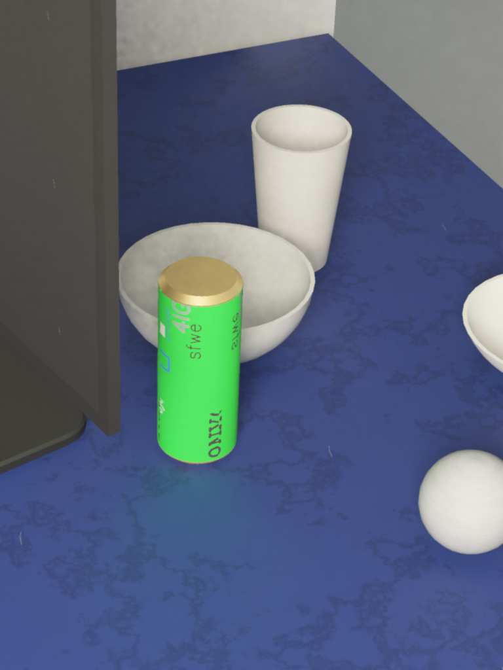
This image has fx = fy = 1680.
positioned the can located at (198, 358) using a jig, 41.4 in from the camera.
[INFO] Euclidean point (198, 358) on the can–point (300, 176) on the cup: 9.2 in
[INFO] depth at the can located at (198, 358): 41.4 in
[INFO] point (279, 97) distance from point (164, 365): 20.6 in
